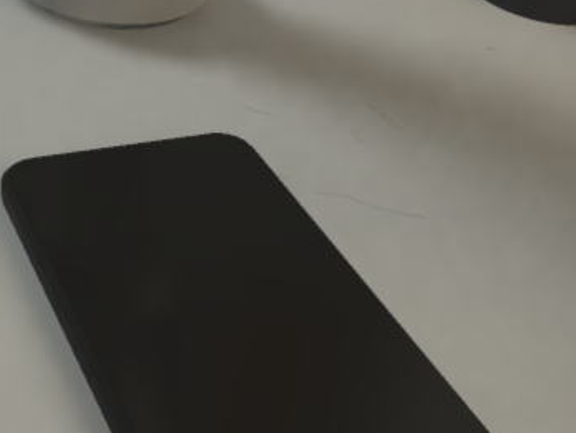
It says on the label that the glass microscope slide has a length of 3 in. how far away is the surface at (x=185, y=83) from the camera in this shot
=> 12 in, roughly.
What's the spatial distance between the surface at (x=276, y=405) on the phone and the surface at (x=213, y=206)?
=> 2.6 in
